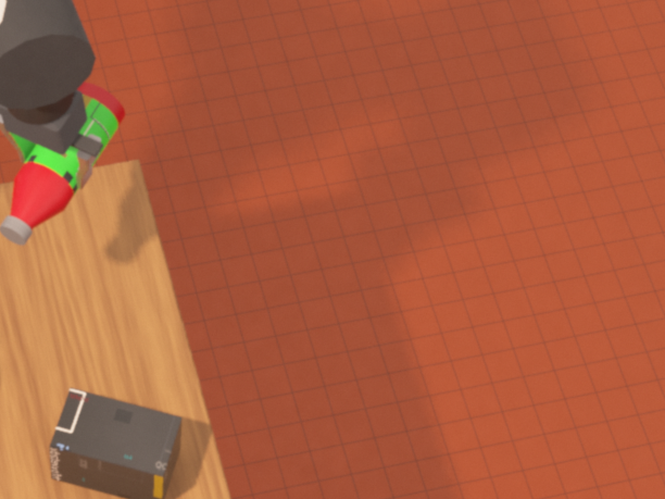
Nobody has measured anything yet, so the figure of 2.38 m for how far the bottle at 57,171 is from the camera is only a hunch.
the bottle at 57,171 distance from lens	1.98 m.
